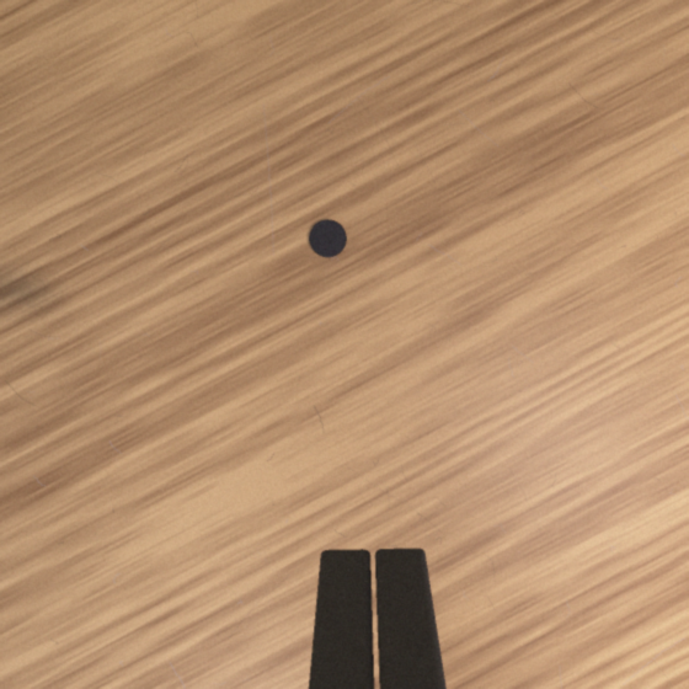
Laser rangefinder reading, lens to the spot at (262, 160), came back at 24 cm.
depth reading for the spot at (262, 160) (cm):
24
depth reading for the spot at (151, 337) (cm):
24
